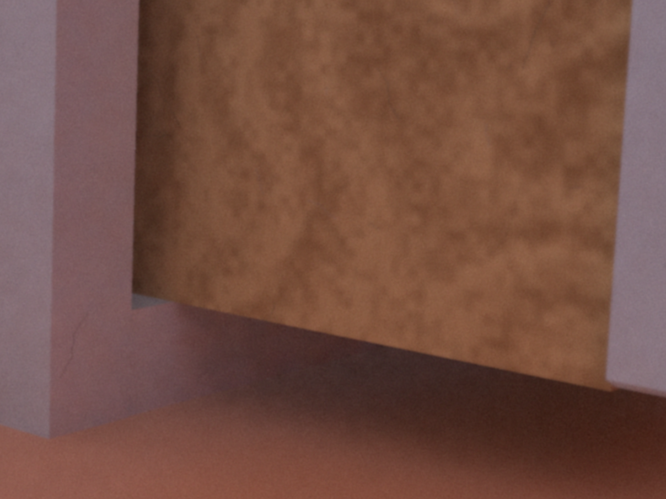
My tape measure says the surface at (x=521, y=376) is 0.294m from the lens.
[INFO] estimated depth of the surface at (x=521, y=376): 0.294m
